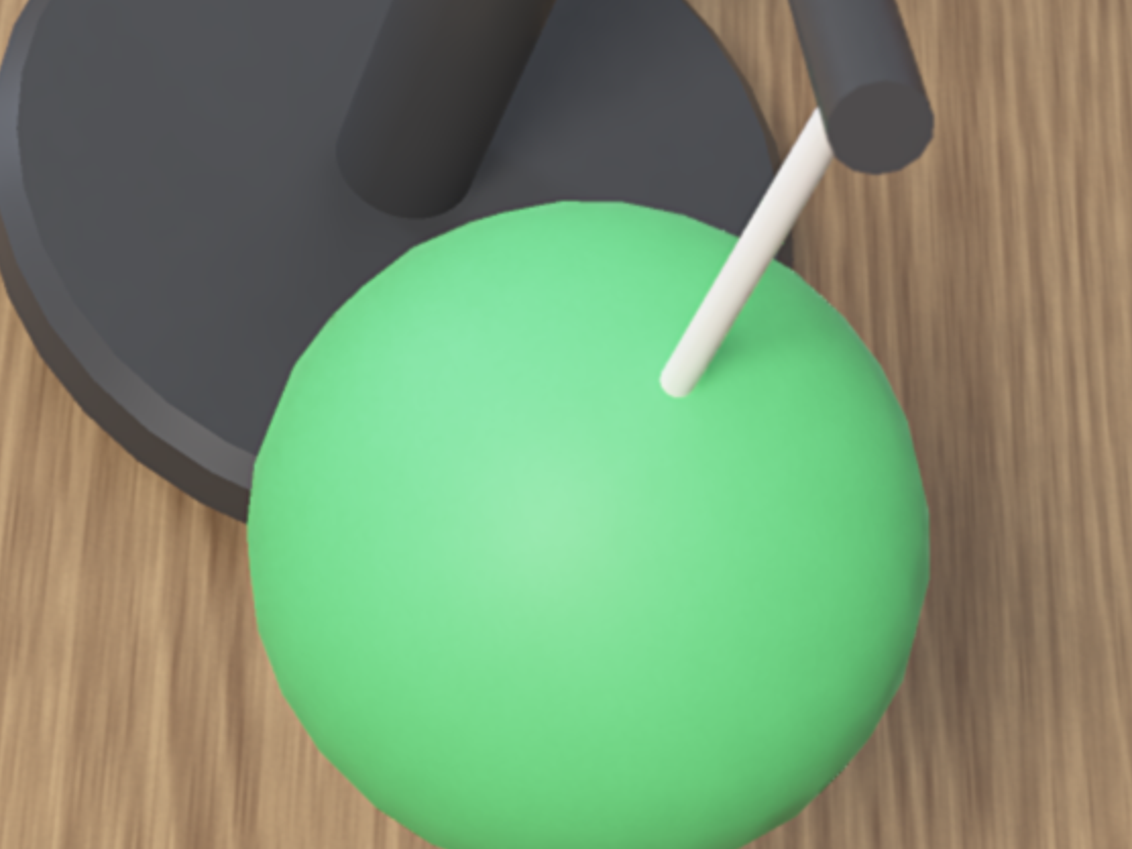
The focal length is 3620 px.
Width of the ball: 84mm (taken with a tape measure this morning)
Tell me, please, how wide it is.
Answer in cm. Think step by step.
Physical span = 8.4 cm (your figure)
No estimate is needed, so the answer is 8.4 cm.
